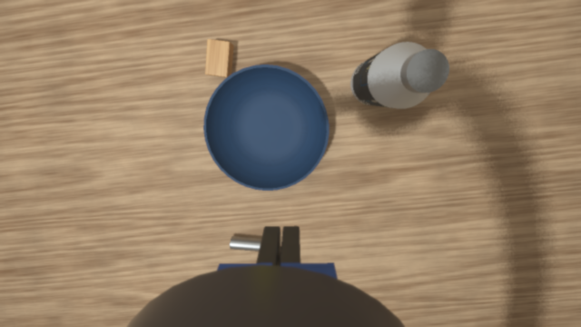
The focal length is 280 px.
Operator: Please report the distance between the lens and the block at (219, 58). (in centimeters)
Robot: That's 33.1 cm.
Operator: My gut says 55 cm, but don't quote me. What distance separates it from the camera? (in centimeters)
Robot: About 33.1 cm from the camera.
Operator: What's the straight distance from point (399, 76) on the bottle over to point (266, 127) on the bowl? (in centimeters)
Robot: Looks like 19 cm.
